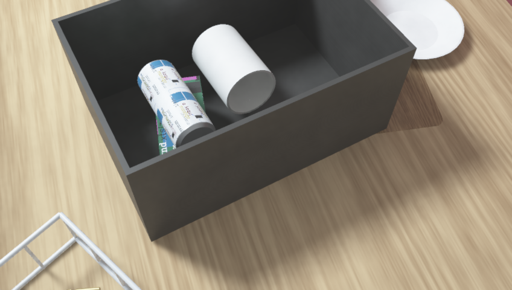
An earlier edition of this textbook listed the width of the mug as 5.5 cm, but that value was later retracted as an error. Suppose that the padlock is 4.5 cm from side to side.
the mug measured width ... 7.5 cm.
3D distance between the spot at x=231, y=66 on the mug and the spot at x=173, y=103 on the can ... 10.5 cm.
